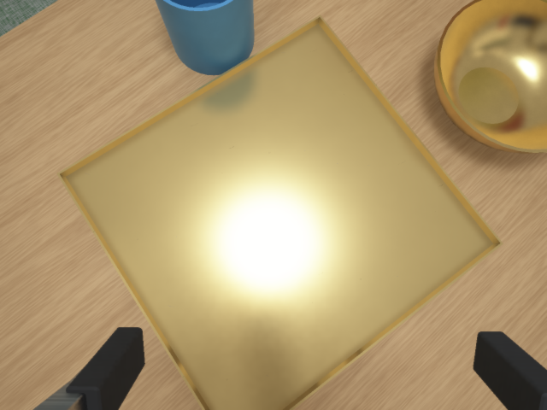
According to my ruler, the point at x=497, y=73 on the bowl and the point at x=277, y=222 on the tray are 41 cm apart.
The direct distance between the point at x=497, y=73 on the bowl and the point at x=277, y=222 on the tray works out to 41 cm.
